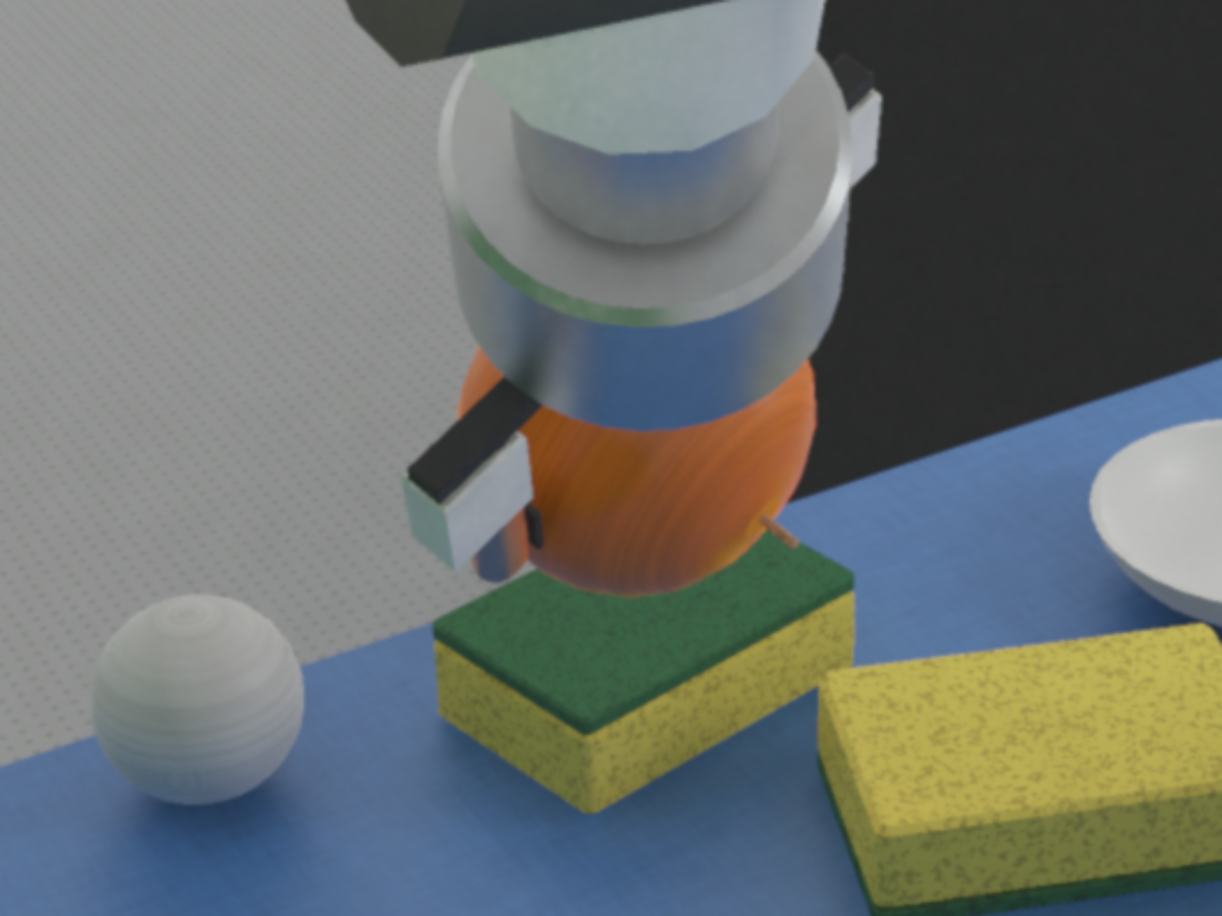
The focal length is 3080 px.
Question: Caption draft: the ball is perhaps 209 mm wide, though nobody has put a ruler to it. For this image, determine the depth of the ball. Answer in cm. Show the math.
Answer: True size ≈ 5.5 cm
Endpoints: (122, 774), (272, 625)
Size in pixels = sqrt((272 - 122)^2 + (774 - 625)^2) = 211 px
Depth = focal length * true size / size in pixels = 3080 * 5.5 / 211 = 80.3 cm
